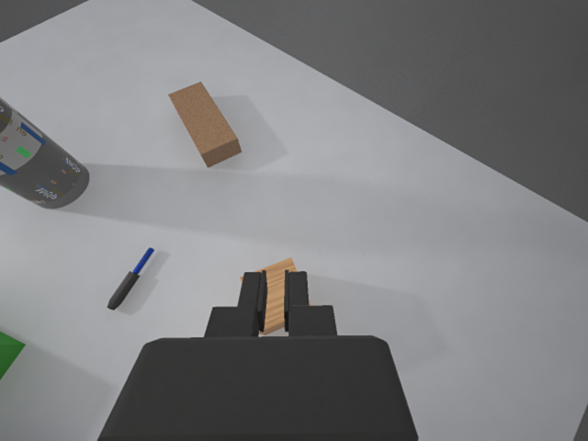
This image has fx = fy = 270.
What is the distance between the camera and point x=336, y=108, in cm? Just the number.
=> 37.8
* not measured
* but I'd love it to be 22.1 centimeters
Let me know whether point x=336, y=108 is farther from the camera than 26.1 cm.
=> yep
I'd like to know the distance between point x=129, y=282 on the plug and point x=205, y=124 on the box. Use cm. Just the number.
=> 20.3
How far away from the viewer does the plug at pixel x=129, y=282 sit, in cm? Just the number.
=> 27.1
